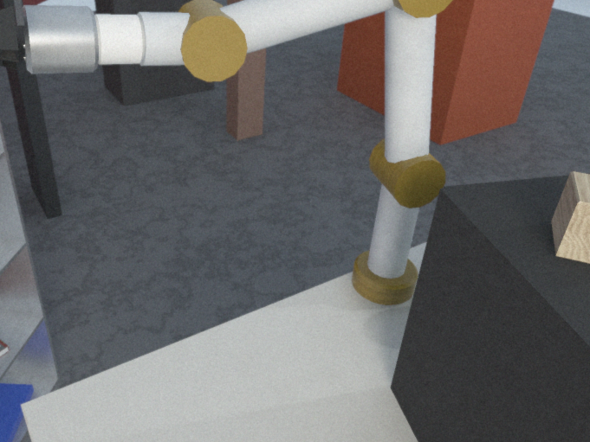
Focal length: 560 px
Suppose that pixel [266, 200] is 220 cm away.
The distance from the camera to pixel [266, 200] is 220 cm.
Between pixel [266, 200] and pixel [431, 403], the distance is 168.3 cm.
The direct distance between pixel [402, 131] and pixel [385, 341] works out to 26 cm.
